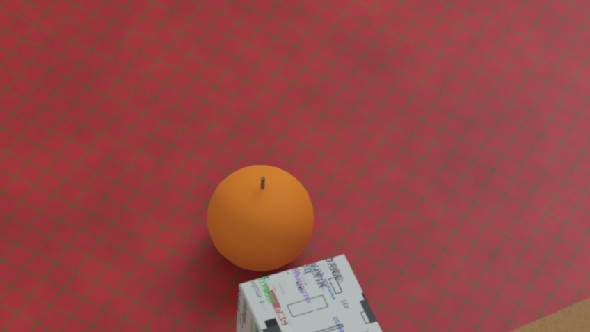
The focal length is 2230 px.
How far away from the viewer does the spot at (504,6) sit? 158 cm
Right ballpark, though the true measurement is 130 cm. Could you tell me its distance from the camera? 130 cm
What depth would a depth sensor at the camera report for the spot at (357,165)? 122 cm
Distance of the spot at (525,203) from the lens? 121 cm
